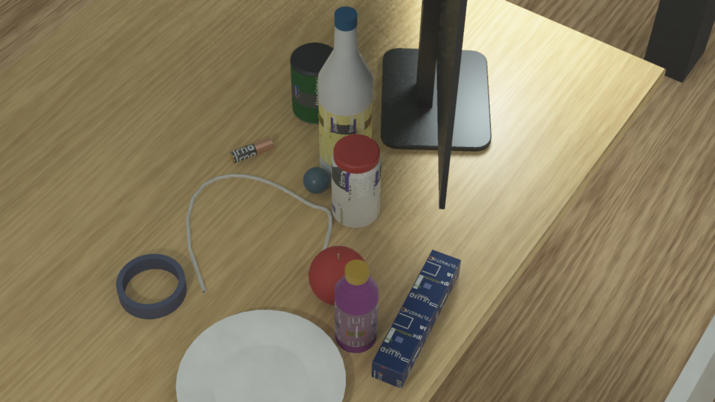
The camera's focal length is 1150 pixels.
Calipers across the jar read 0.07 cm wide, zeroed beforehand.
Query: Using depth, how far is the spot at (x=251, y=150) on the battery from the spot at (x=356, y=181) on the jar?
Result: 0.23 meters
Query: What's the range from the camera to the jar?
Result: 1.56 meters
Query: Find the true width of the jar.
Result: That 0.07 cm doesn't fit this picture. I'd estimate 0.07 meters.
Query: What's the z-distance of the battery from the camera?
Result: 1.72 meters
